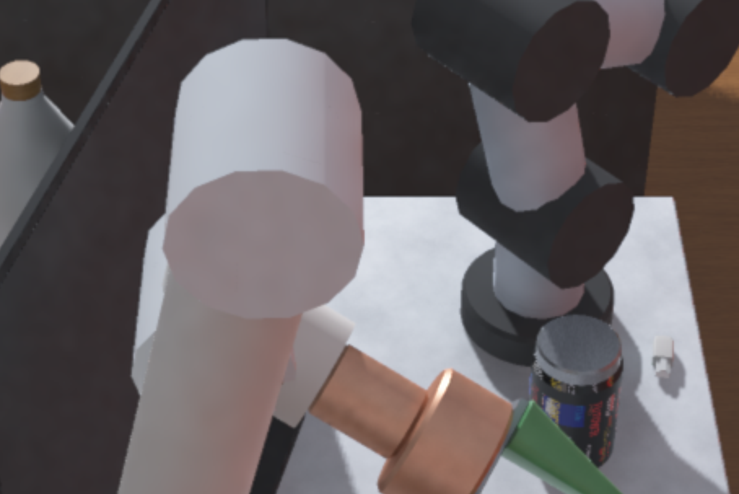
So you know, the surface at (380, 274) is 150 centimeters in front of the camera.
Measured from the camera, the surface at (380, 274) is 150 centimeters away.
